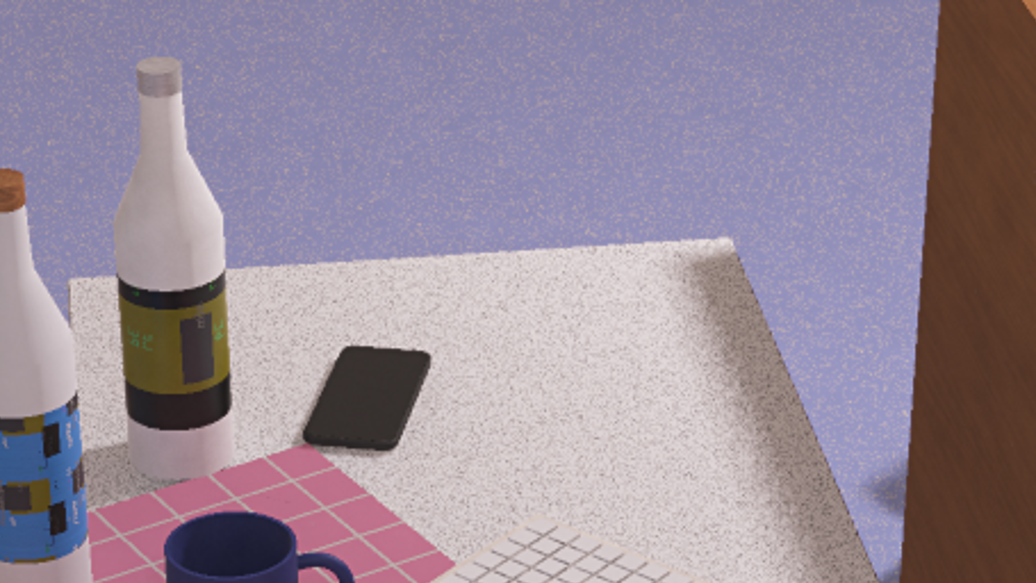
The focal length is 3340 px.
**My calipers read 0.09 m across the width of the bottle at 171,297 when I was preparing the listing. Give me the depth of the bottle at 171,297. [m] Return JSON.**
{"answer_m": 2.8}

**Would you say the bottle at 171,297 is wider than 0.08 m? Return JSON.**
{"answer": true}

